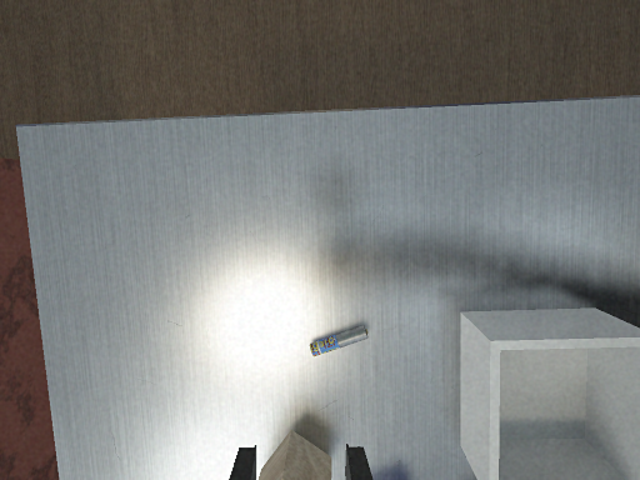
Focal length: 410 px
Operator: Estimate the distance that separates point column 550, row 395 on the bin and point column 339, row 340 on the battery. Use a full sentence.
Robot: Measured in 3D, the distance from point column 550, row 395 on the bin to point column 339, row 340 on the battery is 16.8 cm.
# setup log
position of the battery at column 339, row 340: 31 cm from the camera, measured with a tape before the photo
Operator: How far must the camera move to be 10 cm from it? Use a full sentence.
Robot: That would be 21 cm.
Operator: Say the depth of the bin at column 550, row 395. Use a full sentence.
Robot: In camera coordinates, the bin at column 550, row 395 has a depth of 31.7 cm.
